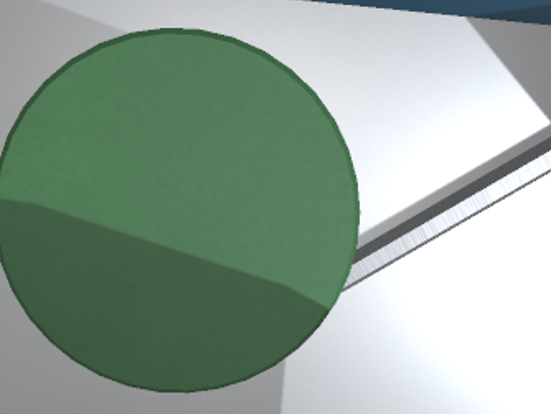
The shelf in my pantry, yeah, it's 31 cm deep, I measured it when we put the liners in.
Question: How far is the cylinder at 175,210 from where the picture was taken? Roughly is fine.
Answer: Around 7 cm

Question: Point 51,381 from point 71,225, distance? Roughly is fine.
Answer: Around 5 cm

